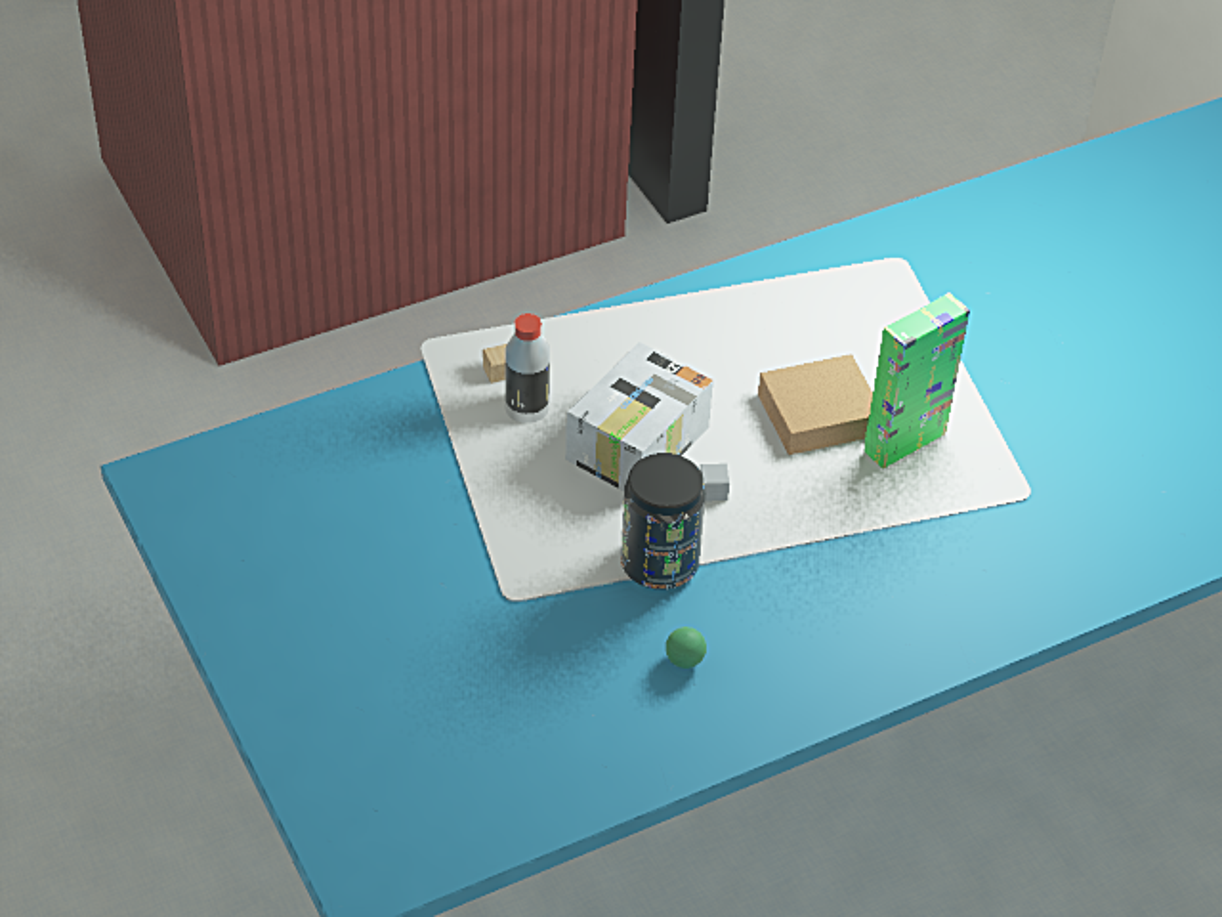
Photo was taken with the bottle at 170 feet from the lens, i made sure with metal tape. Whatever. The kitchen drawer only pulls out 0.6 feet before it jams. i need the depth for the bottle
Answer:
About 8.8 feet, going by the photo. Is 170 feet a typo?
